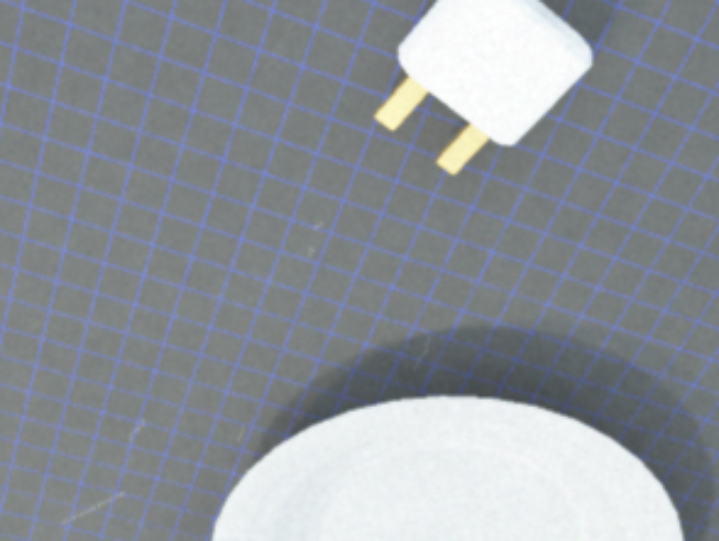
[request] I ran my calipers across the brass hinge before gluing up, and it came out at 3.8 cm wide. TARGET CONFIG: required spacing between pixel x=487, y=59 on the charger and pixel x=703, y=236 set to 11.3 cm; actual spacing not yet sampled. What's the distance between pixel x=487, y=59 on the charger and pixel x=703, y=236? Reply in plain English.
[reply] A string stretched from pixel x=487, y=59 on the charger to pixel x=703, y=236 would measure 9.6 cm.
